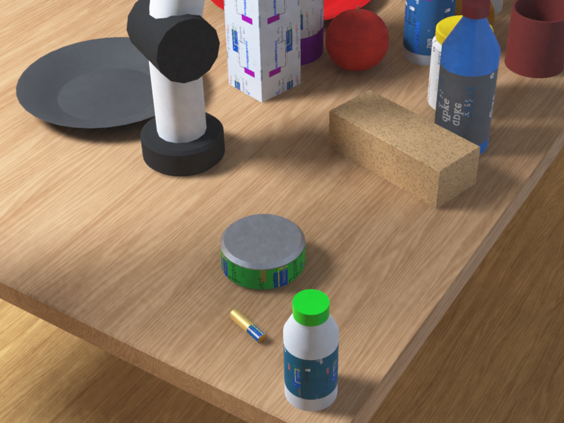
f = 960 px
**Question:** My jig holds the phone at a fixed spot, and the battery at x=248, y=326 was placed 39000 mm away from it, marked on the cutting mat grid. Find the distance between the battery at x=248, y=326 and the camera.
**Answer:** I think there's been a mix-up: it looks like 889 mm, not 39000 mm.

